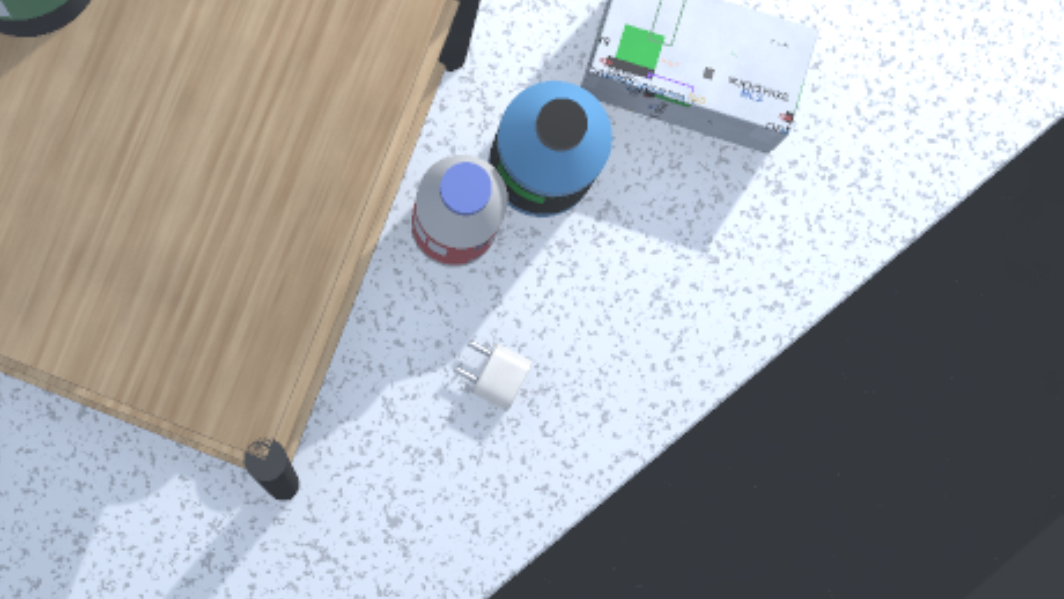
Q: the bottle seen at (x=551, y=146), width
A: Approx. 0.07 m.
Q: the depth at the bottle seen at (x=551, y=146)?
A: Approx. 1.46 m.
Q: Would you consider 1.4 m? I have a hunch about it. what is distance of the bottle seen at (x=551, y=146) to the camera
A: Approx. 1.46 m.
